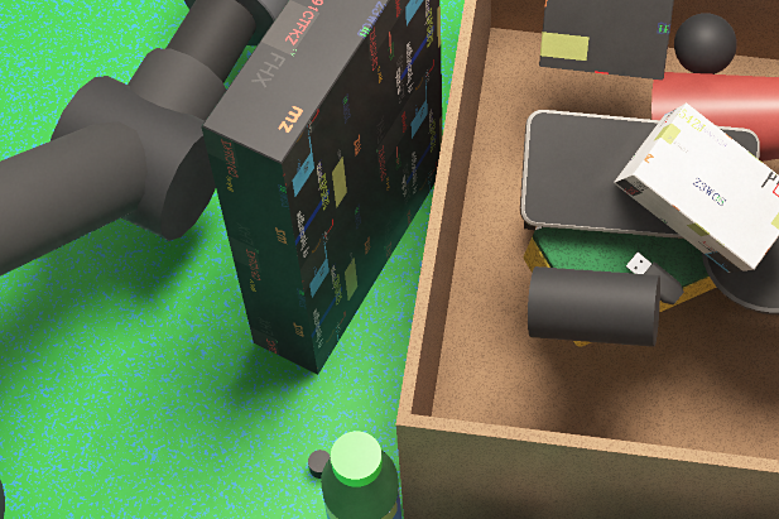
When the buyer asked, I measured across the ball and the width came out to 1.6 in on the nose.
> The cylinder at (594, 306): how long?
3 in
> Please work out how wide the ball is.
1.6 in
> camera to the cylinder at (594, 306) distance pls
42.3 in
